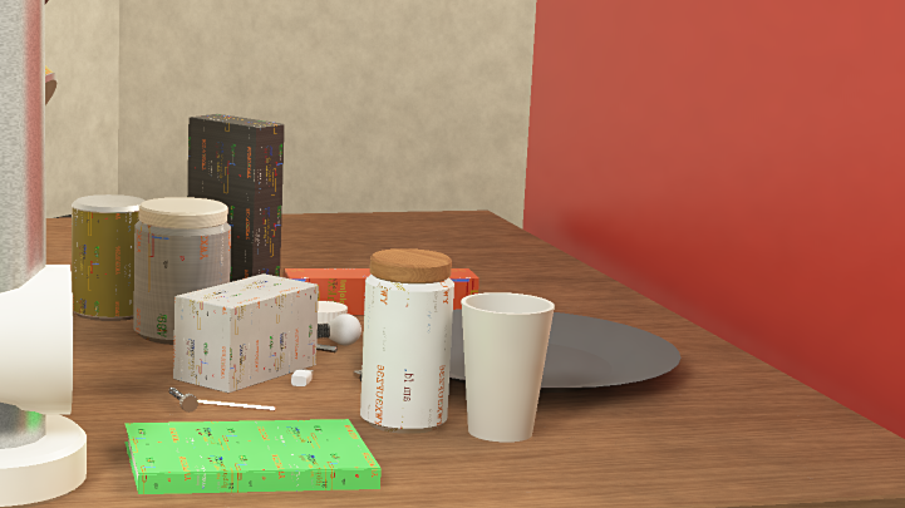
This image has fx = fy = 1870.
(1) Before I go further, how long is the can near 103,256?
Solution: I make the can near 103,256 about 0.12 metres.
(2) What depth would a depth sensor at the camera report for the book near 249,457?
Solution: It's 1.33 metres away.
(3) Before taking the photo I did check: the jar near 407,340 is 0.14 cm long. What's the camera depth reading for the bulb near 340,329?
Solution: Depth: 1.69 metres.
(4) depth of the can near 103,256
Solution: 1.75 metres from the camera.
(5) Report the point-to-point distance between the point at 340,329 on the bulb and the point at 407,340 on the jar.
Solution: Approximately 0.27 metres.
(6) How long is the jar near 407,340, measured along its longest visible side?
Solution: About 0.14 metres, going by the photo. Is 0.14 cm a typo?
